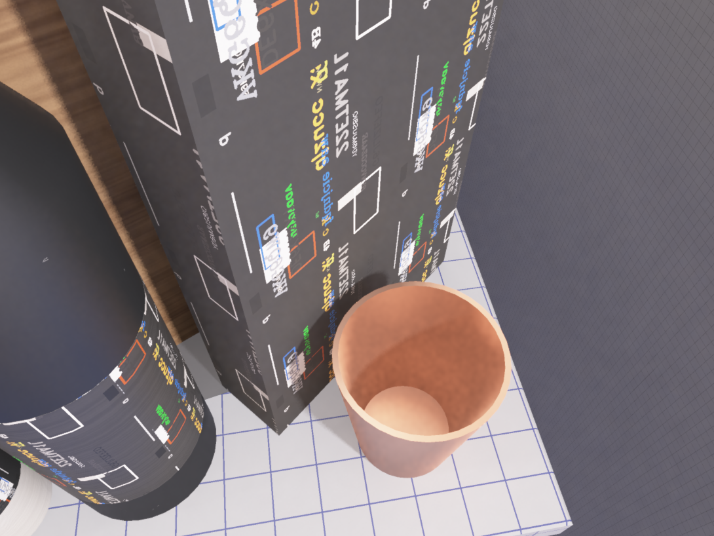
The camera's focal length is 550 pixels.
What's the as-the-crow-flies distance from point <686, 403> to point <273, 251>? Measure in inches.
17.4
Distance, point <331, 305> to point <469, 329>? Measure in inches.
3.1
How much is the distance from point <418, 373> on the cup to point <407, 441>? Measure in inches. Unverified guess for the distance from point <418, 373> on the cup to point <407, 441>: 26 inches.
4.3
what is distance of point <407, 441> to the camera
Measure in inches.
10
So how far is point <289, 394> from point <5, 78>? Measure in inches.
8.3
